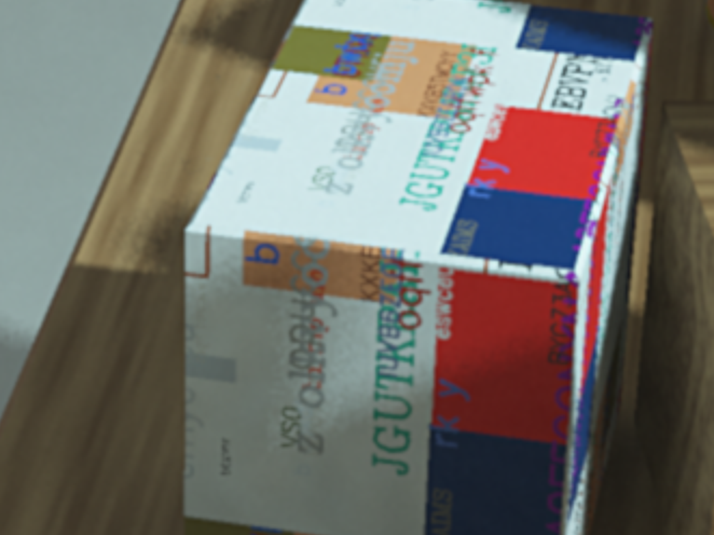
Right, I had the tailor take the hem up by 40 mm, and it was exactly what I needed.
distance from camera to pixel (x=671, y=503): 459 mm
